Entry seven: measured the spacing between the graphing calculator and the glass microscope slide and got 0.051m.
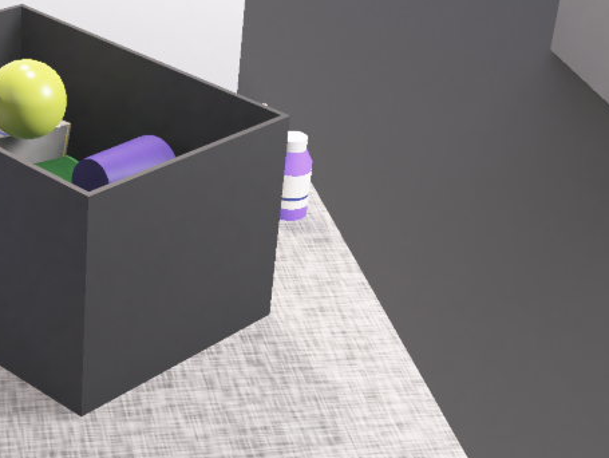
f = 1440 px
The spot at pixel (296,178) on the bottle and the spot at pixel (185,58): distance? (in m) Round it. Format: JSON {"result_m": 0.5}
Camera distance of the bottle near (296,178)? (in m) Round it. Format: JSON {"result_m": 1.6}
